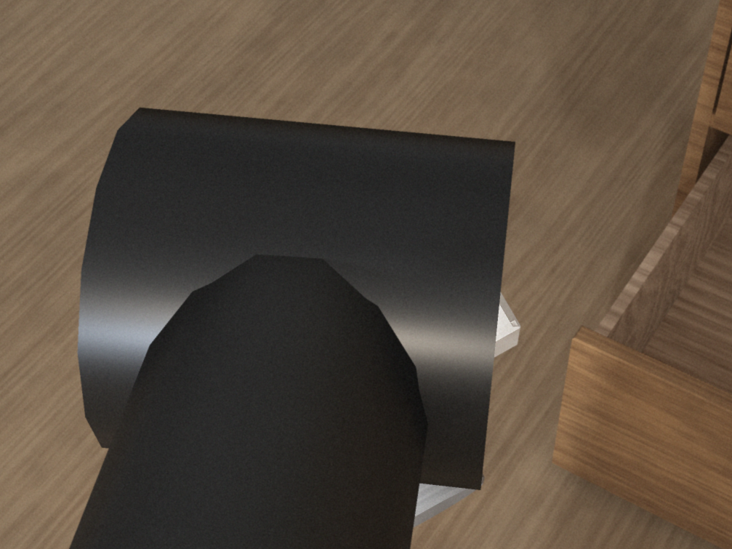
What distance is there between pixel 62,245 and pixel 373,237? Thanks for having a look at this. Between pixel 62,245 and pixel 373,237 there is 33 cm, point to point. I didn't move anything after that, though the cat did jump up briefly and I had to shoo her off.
33 cm

